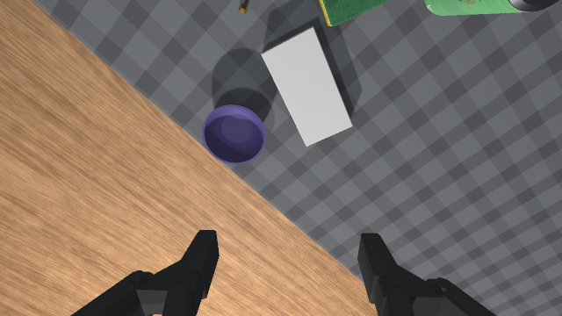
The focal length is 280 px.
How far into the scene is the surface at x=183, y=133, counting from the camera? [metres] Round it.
I'd say 1.15 m.
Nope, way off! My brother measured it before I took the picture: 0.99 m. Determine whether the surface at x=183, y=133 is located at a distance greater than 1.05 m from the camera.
No.
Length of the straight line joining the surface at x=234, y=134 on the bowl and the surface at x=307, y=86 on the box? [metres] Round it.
It comes to 0.1 m.
